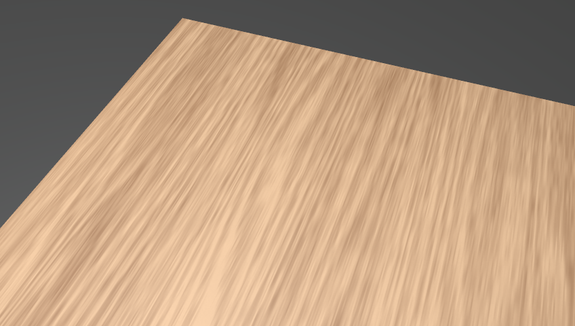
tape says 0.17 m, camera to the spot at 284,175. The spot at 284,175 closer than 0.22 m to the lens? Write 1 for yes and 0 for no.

1

